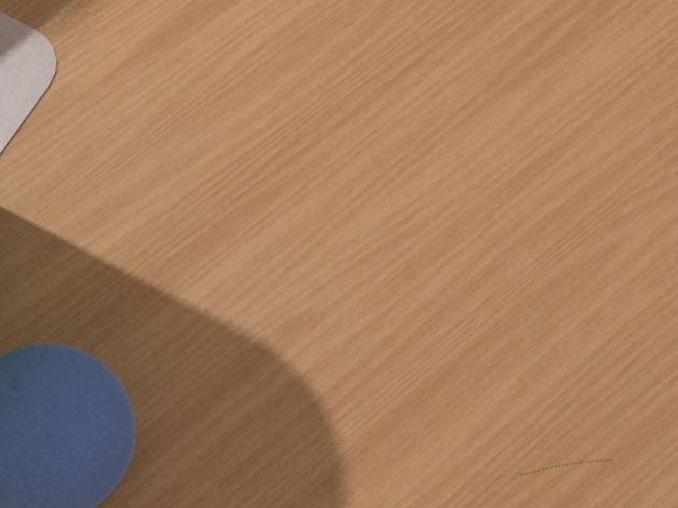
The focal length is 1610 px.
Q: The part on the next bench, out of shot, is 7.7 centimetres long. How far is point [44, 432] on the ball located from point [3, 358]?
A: approx. 2.5 centimetres
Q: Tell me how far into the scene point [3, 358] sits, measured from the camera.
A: approx. 37.9 centimetres
